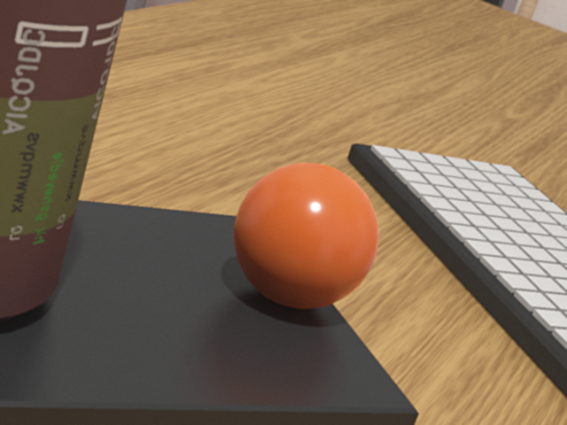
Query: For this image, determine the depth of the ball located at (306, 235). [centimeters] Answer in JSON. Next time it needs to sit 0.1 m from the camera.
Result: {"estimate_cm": 32.6}
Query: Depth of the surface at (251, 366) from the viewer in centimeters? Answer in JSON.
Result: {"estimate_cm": 31.2}
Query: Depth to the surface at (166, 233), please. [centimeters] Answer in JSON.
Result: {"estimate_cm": 37.3}
